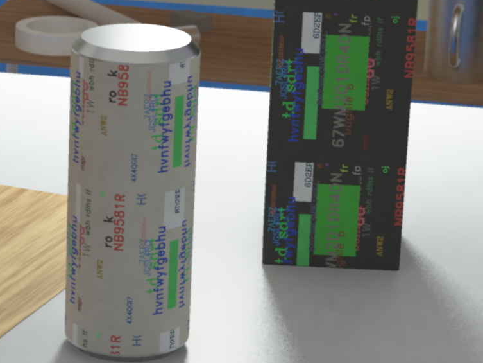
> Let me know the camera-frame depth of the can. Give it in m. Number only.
0.933
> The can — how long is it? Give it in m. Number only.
0.14
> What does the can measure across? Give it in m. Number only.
0.053
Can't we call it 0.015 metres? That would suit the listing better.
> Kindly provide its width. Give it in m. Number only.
0.053
